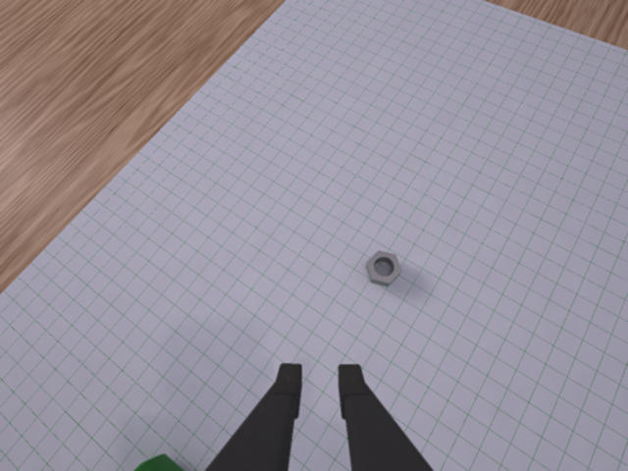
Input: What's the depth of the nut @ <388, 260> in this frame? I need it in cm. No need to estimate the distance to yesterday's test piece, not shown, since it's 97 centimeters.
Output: 22.5 centimeters
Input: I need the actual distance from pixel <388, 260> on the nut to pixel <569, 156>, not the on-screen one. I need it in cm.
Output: 15.4 centimeters
